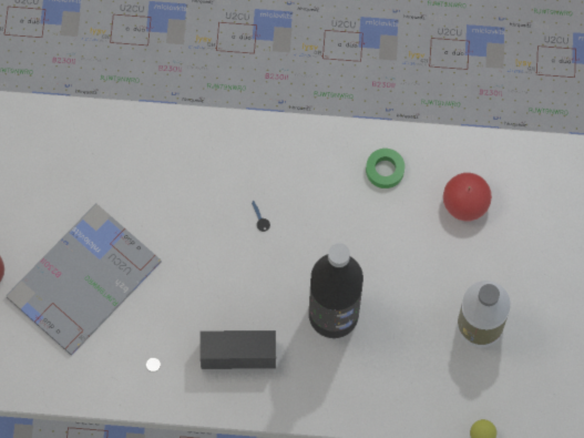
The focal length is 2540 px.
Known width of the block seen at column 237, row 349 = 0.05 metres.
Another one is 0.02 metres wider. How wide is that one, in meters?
0.07
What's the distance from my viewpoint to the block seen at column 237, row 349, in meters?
3.2
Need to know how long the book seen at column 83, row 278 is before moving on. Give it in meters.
0.17
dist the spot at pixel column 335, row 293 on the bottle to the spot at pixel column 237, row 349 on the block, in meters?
0.18
